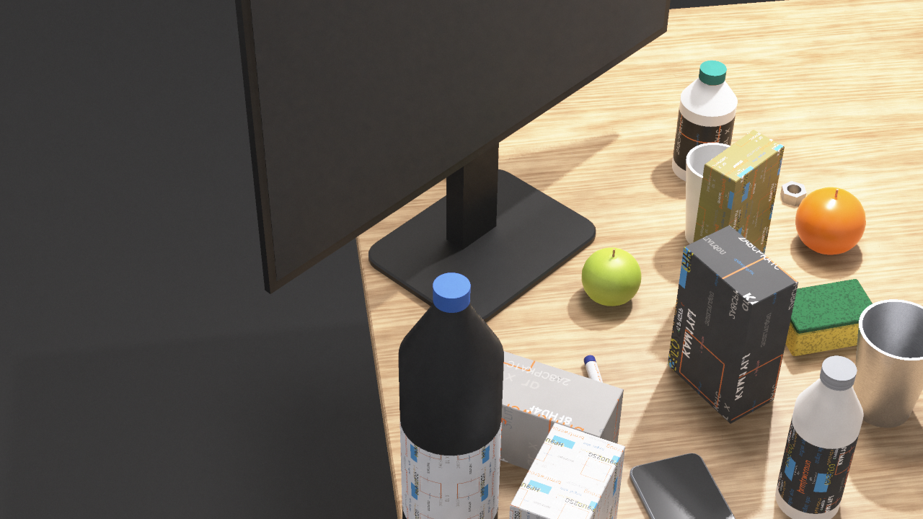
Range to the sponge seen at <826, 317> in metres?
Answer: 1.62
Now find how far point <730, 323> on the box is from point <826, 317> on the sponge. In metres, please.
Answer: 0.17
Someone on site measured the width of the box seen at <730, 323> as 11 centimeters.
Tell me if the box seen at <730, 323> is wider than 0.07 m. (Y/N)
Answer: Y
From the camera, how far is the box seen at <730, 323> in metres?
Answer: 1.46
